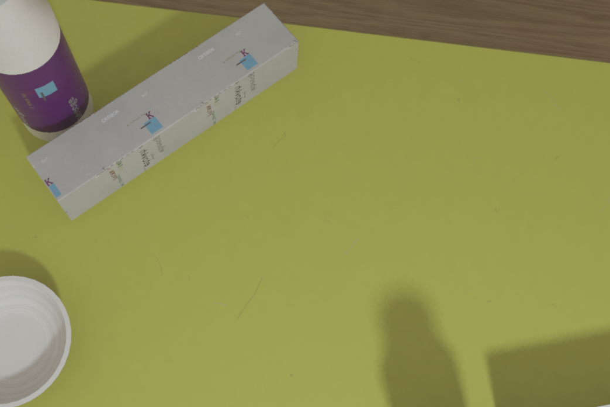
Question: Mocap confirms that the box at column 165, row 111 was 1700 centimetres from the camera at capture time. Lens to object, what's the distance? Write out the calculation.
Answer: 1700 centimetres can't be right, so I'll go by the picture.
Physical size ≈ 19.9 cm
Edge pixels: (48, 188), (286, 27)
Size in pixels = √((286 − 48)² + (188 − 27)²) = 287 px
Focal length ≈ 750 px
Distance from the camera = focal length × physical size ÷ size in pixels = 750 × 19.9 ÷ 287 = 52.0 cm
